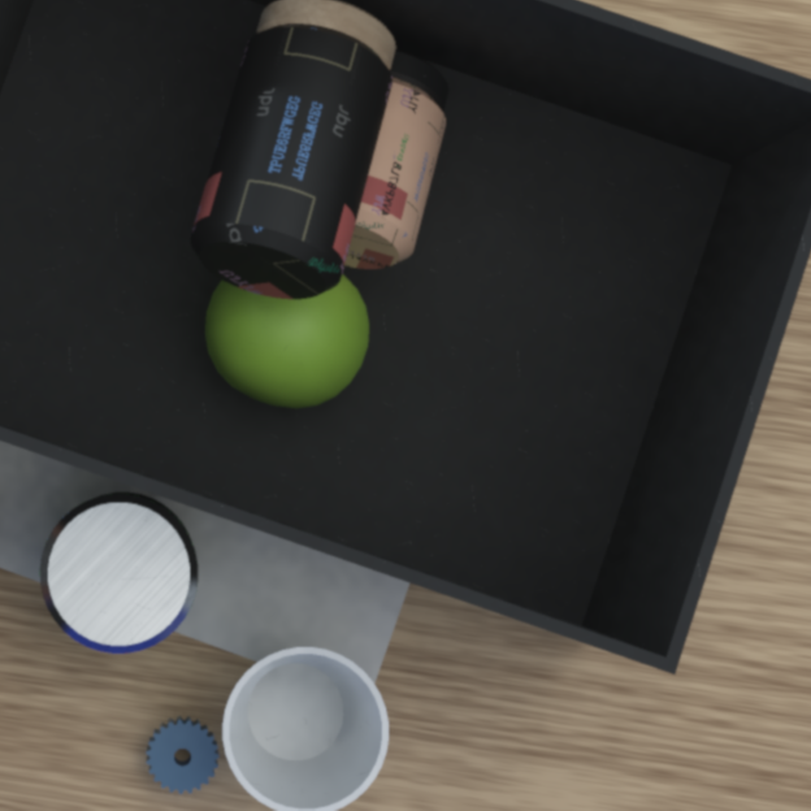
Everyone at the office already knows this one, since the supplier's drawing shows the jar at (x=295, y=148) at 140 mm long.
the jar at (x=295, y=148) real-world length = 140 mm.
